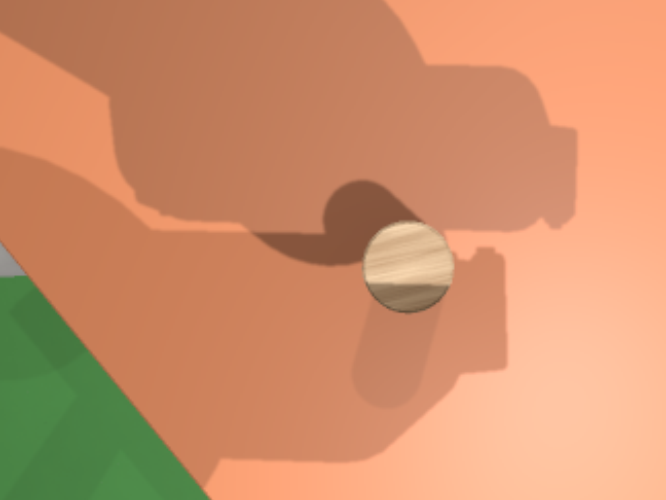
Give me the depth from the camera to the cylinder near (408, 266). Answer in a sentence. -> Along the camera's viewing axis, the cylinder near (408, 266) is 18.2 centimetres out.
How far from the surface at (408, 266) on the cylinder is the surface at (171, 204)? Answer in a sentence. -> The direct distance between the surface at (408, 266) on the cylinder and the surface at (171, 204) works out to 12.1 centimetres.
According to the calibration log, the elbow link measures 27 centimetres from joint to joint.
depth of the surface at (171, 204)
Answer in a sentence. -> The z-distance from the camera to the surface at (171, 204) is 26.2 centimetres.
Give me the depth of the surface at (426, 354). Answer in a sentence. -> The camera is separated from the surface at (426, 354) by 24.2 centimetres.
